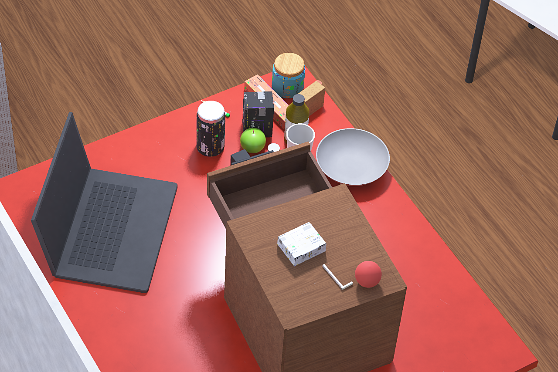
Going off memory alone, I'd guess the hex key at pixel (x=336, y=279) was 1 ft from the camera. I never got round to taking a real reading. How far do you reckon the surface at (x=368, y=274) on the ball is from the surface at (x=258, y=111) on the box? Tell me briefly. roughly 2.5 ft
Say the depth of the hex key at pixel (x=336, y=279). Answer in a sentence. Its depth is about 11.4 ft.
